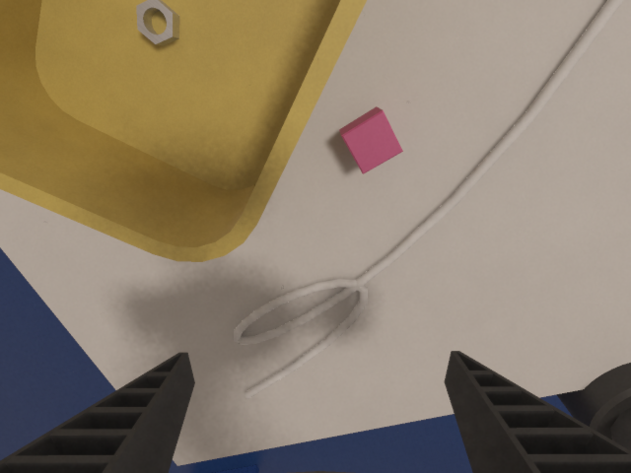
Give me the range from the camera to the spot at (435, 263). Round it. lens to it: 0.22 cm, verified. 0.22 cm can't be right. It looks like about 0.22 meters.
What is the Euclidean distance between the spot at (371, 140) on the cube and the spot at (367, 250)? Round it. Looks like 0.08 meters.
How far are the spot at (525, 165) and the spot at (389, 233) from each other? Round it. Looks like 0.08 meters.
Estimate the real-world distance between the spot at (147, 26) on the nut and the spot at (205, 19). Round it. The distance is about 0.03 meters.
